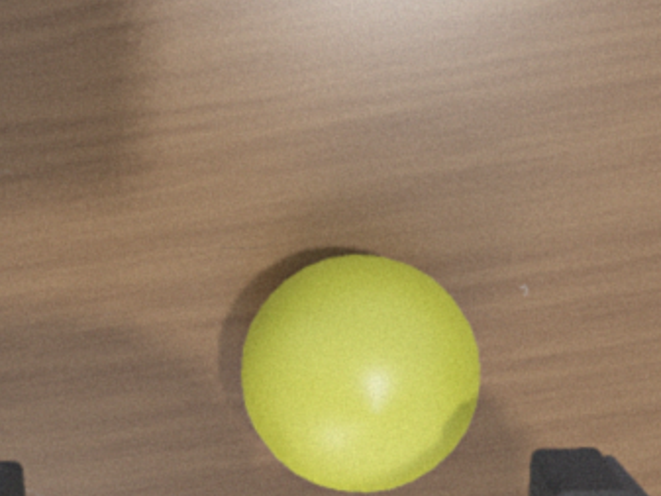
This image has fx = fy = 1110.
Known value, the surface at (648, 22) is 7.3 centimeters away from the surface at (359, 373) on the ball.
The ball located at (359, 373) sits 15 centimeters from the camera.
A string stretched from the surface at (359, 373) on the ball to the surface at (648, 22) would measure 7.3 centimeters.
